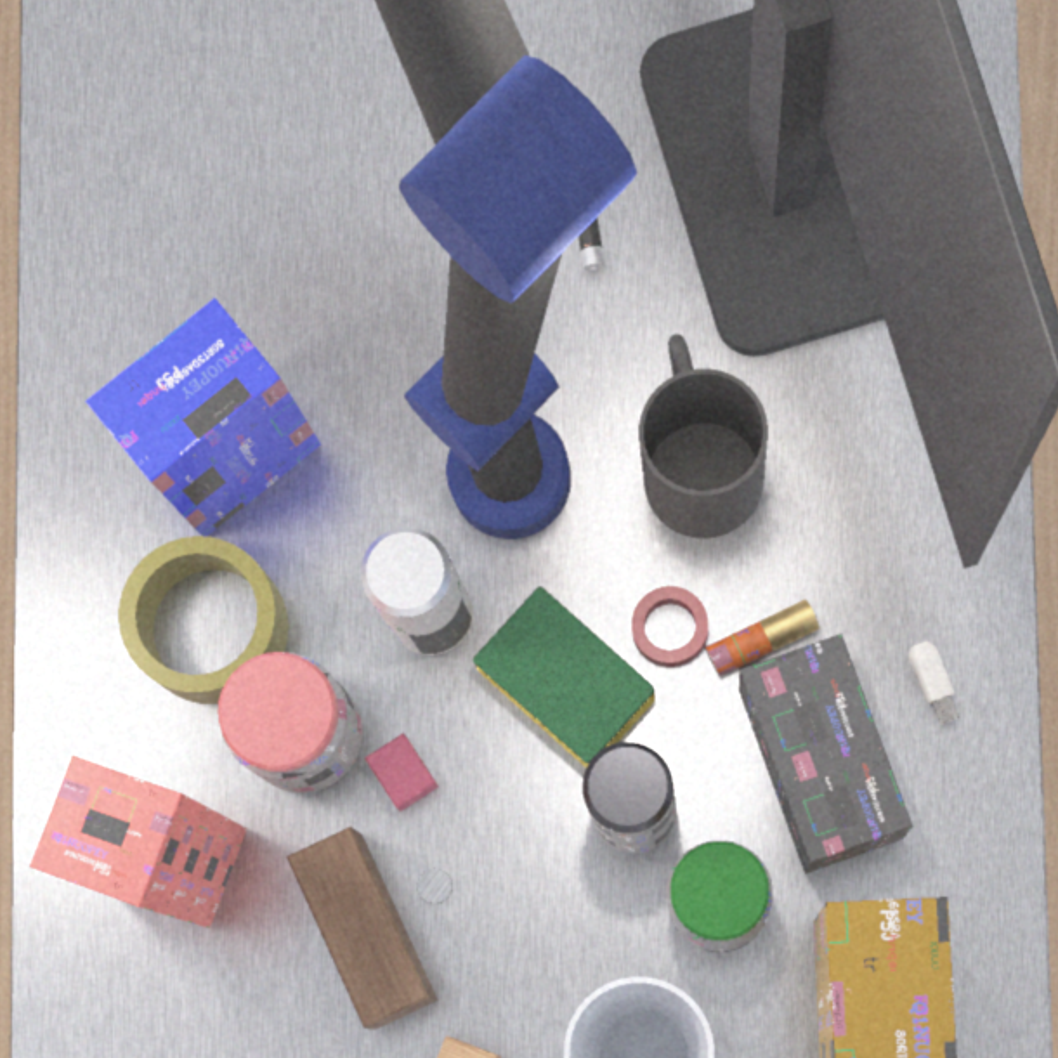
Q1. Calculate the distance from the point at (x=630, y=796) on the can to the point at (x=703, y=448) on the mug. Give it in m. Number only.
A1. 0.27

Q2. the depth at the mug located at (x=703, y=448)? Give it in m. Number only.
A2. 1.51

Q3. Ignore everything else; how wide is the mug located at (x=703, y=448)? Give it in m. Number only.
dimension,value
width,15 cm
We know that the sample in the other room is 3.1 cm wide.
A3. 0.15

